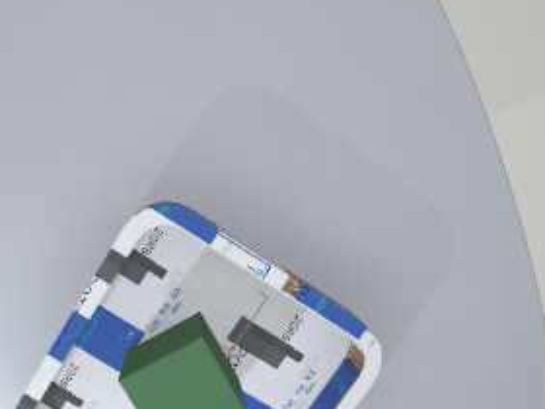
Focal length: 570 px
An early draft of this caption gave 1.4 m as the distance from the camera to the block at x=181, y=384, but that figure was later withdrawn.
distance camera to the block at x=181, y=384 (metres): 0.227
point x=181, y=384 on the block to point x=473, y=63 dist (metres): 1.029
